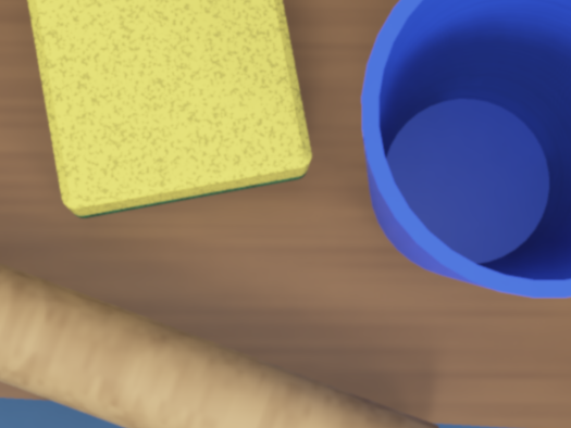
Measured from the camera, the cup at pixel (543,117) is 405 millimeters away.
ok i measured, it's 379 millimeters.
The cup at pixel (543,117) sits 379 millimeters from the camera.
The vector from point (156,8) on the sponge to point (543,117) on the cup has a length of 86 millimeters.
